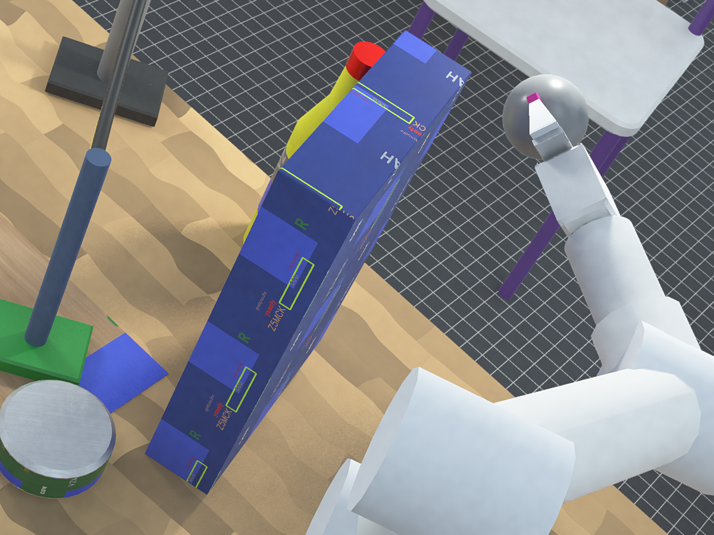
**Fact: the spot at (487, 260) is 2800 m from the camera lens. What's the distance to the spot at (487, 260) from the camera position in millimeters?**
2800 m can't be right. It looks like about 2799 millimetres.

